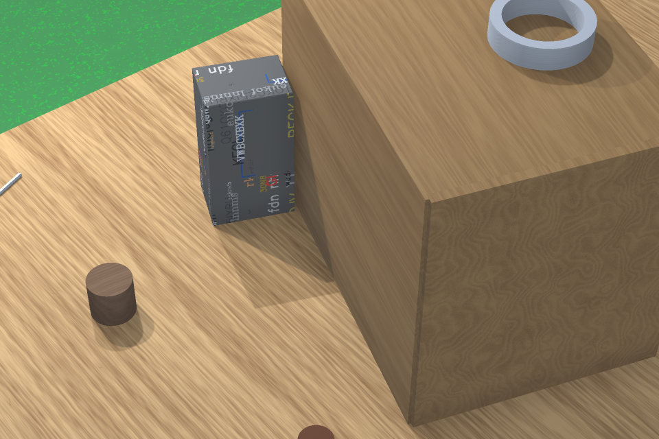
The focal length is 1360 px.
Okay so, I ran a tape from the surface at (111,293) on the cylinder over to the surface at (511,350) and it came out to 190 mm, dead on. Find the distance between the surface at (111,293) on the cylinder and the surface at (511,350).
190 mm
